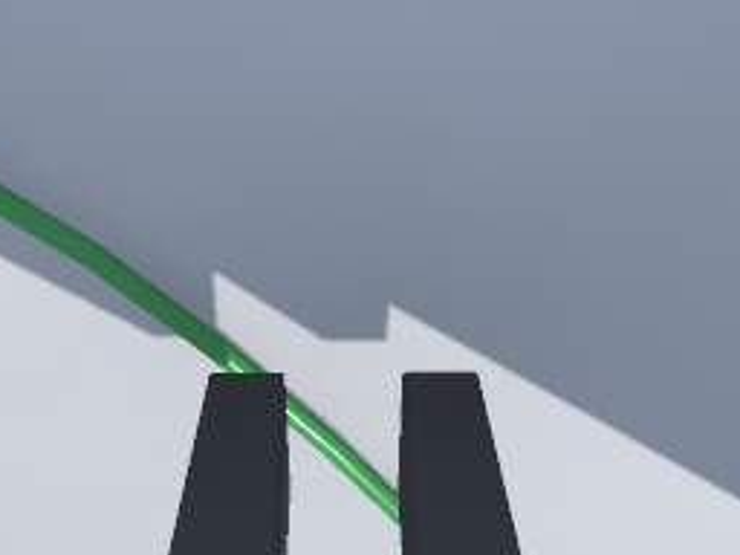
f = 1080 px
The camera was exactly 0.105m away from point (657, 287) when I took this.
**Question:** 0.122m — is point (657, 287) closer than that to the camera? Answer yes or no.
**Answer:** yes

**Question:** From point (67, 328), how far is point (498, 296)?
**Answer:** 0.043m

